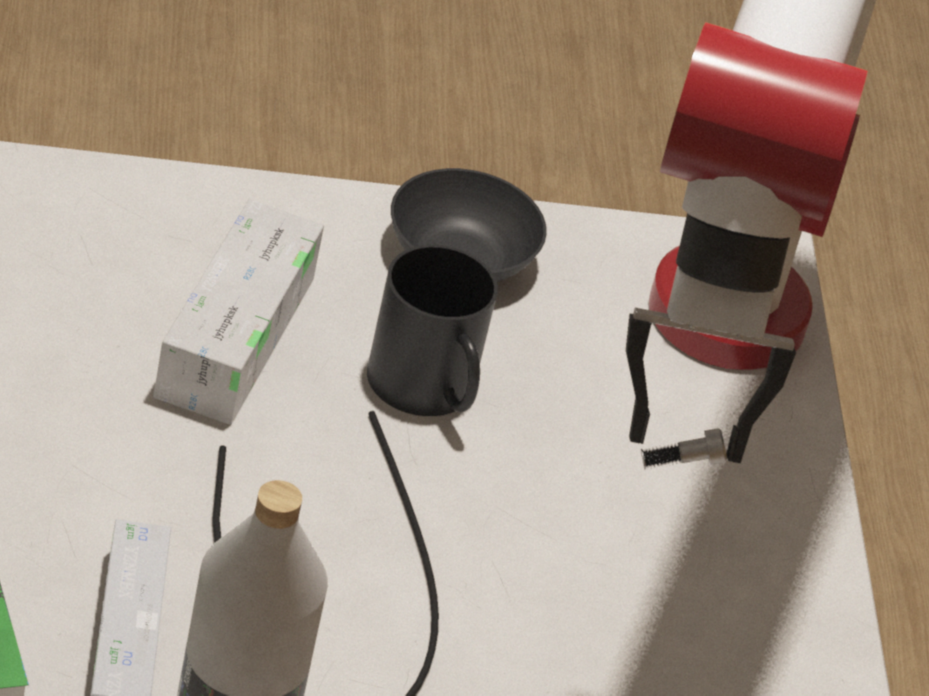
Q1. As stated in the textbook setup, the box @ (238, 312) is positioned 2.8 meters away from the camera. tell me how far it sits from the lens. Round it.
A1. 2.8 meters

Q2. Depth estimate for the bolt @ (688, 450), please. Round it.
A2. 2.4 meters

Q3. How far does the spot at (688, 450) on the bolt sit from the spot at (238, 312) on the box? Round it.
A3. 0.5 meters

